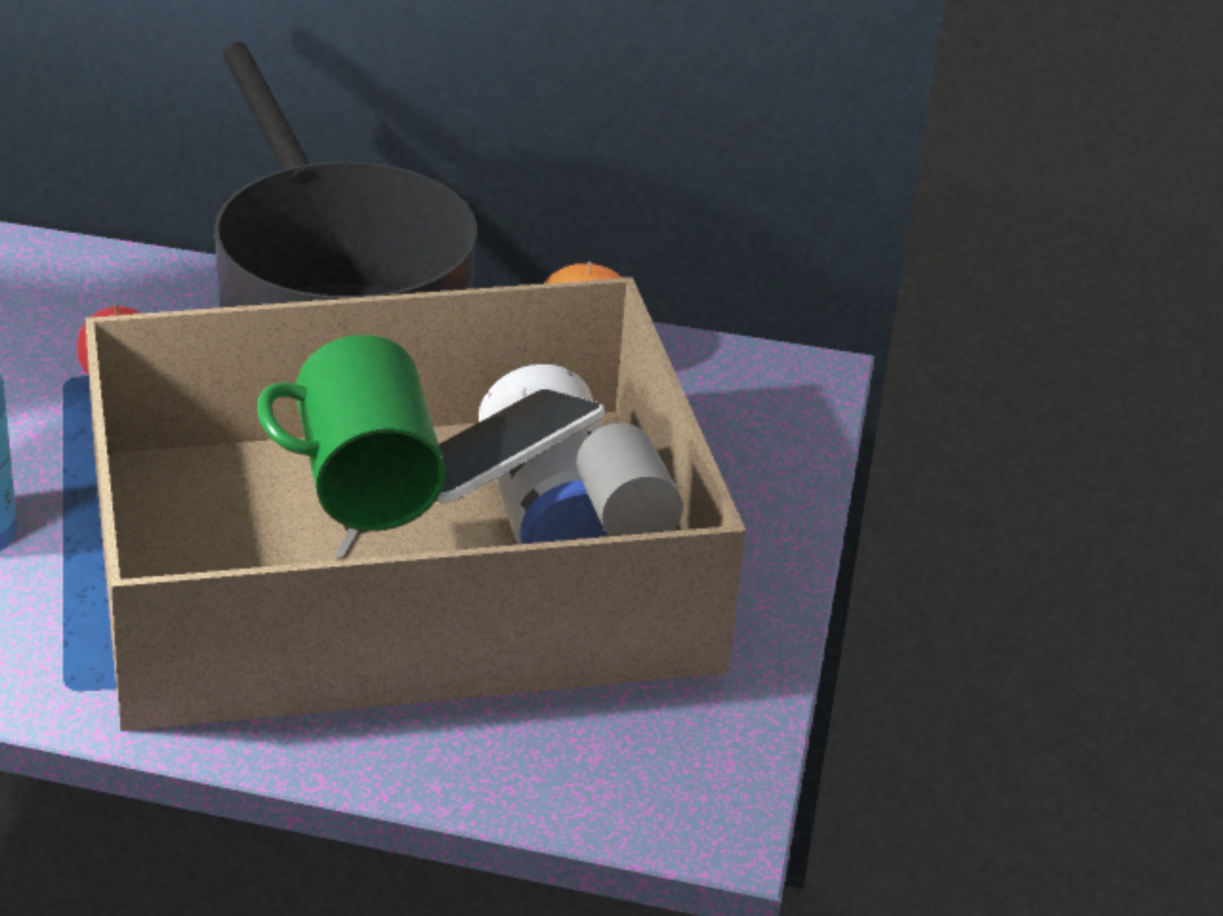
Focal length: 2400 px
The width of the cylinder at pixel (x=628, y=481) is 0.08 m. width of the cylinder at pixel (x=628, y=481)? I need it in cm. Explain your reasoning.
Actual size = 8.0 cm, as given
There's nothing to calculate: the width is 8.0 cm.
